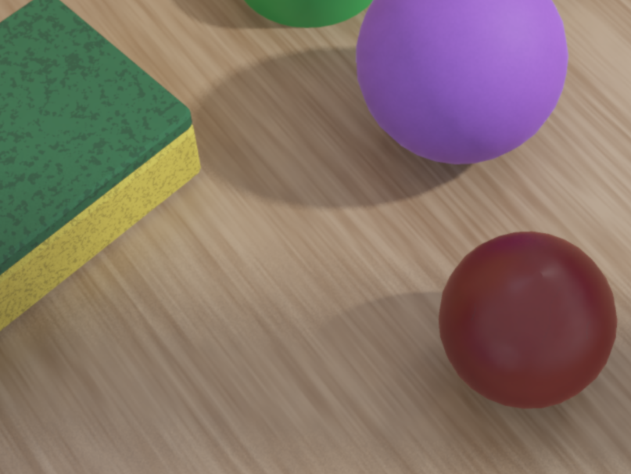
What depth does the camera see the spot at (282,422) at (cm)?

About 32 centimetres.

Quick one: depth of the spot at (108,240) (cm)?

About 34 centimetres.

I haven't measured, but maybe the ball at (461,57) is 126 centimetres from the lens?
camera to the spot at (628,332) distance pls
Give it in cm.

About 33 centimetres.

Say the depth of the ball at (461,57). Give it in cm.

About 31 centimetres.

